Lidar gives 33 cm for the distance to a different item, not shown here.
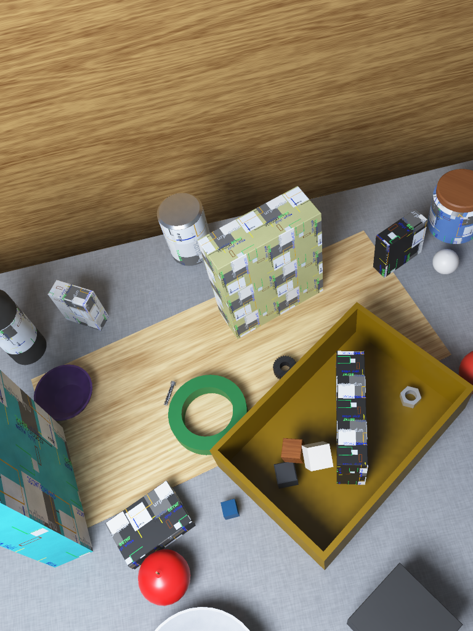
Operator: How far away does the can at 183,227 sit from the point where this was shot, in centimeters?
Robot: 99.8 cm
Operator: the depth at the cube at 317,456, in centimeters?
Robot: 82.4 cm
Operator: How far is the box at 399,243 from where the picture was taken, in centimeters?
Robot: 96.8 cm
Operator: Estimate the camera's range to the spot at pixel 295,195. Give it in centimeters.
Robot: 88 cm
